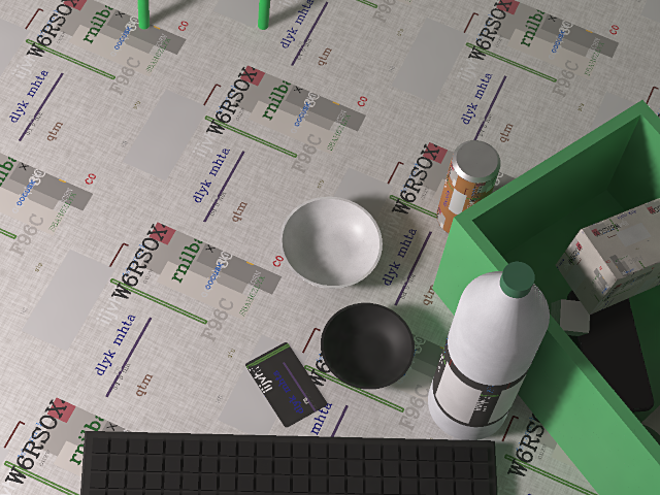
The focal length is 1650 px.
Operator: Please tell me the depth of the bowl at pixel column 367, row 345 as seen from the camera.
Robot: 1.81 m.
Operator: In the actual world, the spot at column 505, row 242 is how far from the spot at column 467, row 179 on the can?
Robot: 0.11 m.
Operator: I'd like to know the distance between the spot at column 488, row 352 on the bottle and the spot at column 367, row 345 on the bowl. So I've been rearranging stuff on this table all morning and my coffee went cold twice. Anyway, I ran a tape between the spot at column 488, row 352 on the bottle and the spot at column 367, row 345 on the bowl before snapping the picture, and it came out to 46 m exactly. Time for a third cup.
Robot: Roughly 0.26 m. The 46 m figure must have the wrong number or unit.
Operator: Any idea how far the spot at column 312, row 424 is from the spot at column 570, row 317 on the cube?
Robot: 0.3 m.
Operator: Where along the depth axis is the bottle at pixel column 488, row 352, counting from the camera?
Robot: 1.57 m.
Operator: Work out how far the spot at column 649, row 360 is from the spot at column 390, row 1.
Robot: 0.55 m.
